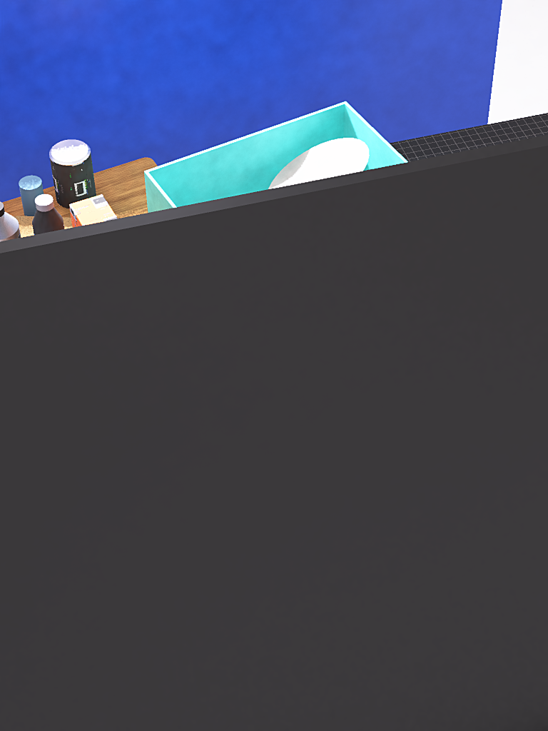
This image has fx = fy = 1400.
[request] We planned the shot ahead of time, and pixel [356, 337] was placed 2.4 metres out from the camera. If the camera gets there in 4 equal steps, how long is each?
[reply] 0.6 metres
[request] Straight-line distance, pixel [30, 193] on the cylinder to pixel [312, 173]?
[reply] roughly 0.66 metres
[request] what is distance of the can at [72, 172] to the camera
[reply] roughly 3.25 metres
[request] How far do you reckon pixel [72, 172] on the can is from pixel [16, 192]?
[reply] roughly 0.6 metres
